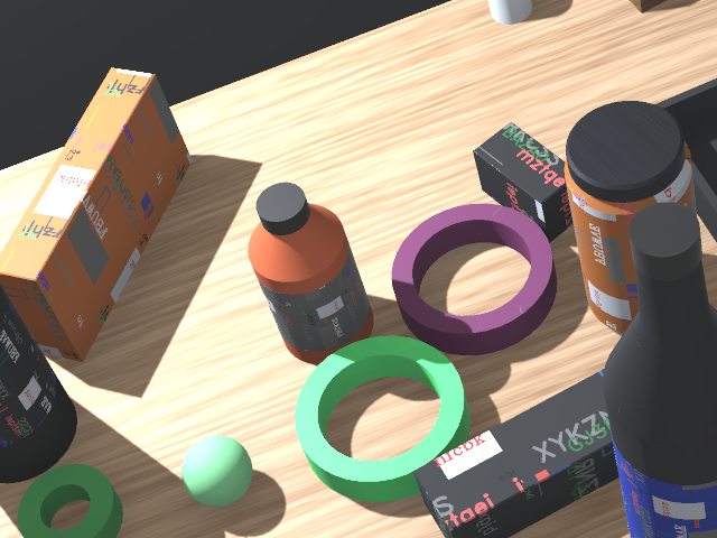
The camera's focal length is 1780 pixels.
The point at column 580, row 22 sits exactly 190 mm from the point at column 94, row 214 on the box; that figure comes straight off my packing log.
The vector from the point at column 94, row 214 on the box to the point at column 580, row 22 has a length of 190 mm.
